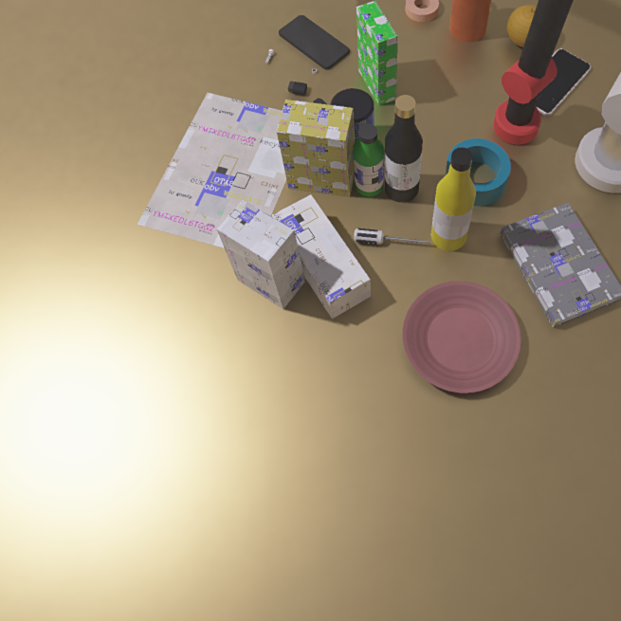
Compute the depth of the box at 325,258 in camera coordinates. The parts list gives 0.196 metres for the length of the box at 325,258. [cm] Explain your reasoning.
Real size = 19.6 cm (given)
Endpoints: (290, 205), (354, 304)
Size in pixels = √((354 - 290)² + (304 - 205)²) = 118 px
Focal length ≈ 720 px
Depth = focal length · real size / size in pixels = 720 · 19.6 / 118 = 119.6 cm
